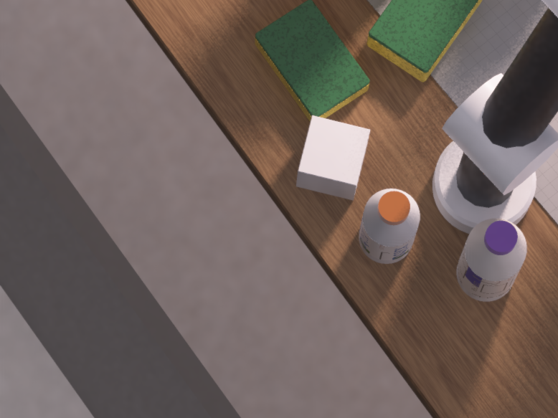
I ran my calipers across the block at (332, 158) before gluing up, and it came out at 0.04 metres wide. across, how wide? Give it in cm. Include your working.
Physical size = 4.0 cm (from the question)
Answer: 4.0 cm
